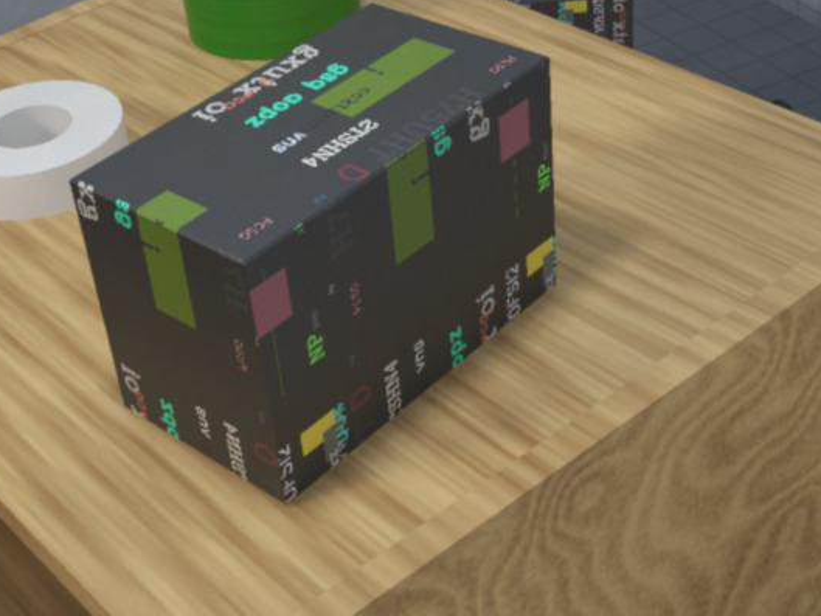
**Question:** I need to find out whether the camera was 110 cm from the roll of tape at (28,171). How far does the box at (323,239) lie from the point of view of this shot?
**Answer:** 38.7 cm

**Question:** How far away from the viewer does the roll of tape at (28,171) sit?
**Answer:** 54.1 cm

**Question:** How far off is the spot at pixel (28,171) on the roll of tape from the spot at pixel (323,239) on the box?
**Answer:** 18.8 cm

